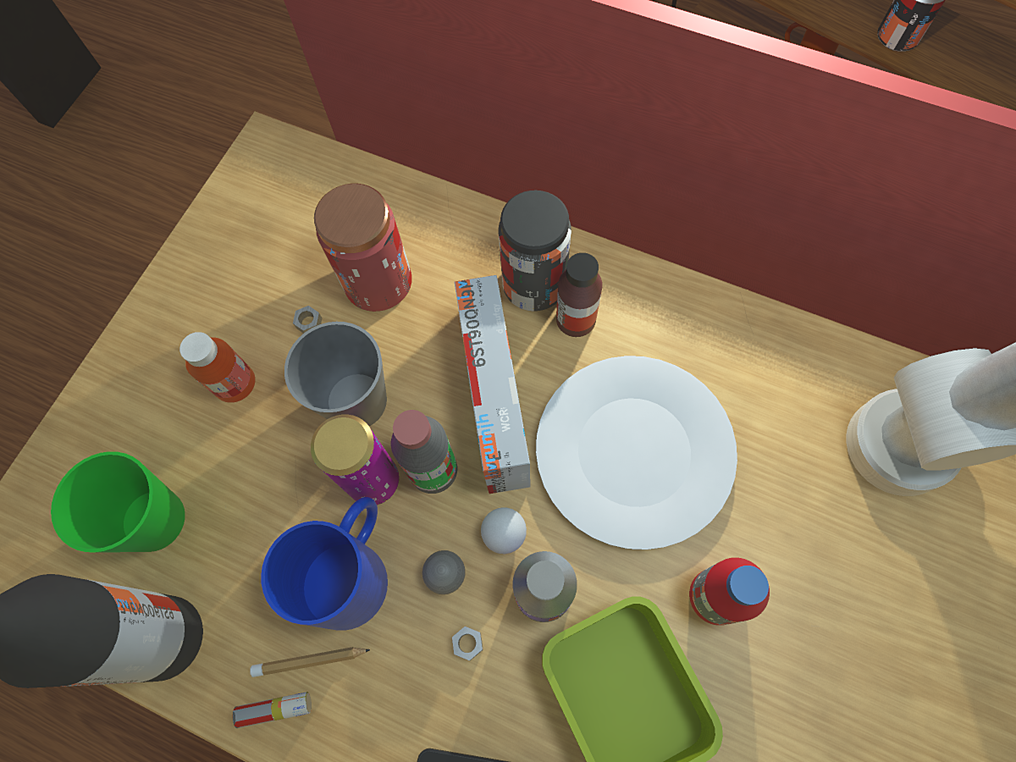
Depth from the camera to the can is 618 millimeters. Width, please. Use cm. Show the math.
Distance from the camera = 61.8 cm, as given
Edges: (335, 482), (377, 439)
Apparent span = sqrt((377 - 335)^2 + (482 - 439)^2) = 60 px
Focal length: about 740 px
True span = distance from the camera * apparent span / focal length = 61.8 * 60 / 740 = 5.0 cm
